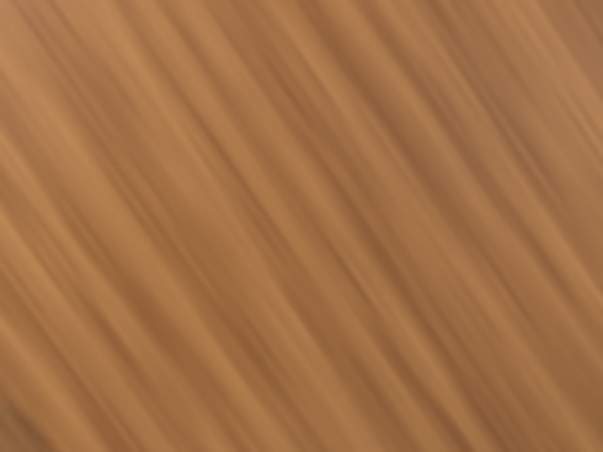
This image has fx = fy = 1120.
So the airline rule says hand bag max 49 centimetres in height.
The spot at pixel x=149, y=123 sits 26 centimetres from the camera.
